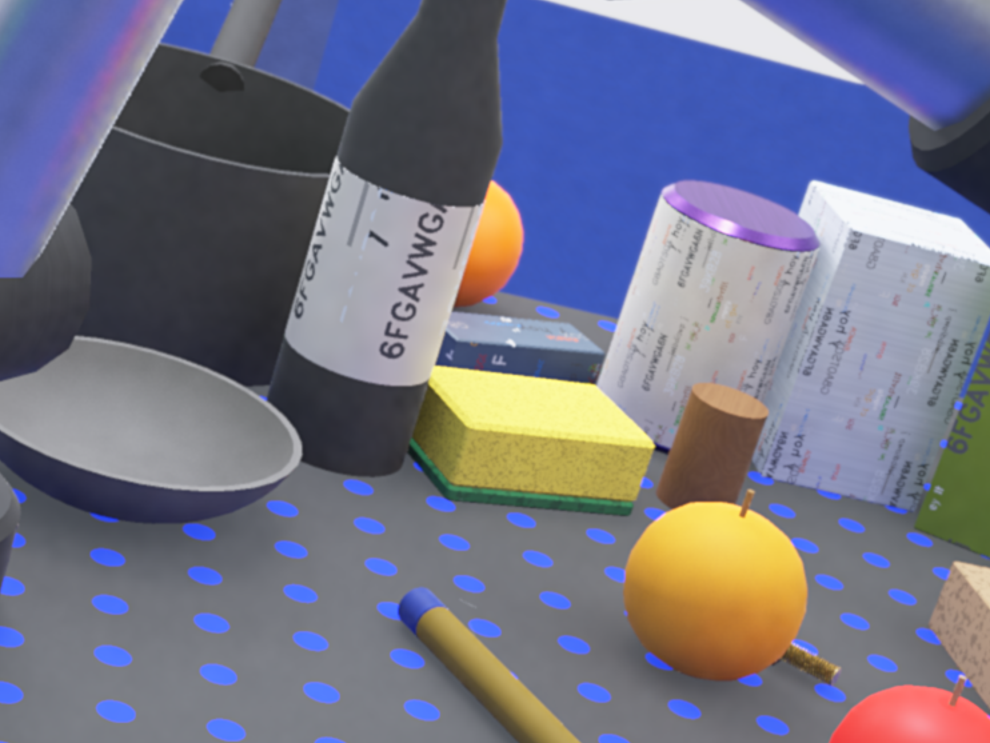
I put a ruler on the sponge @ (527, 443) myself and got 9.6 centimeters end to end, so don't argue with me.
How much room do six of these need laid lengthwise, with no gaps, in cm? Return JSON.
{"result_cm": 57.6}

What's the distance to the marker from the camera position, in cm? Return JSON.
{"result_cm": 75.7}

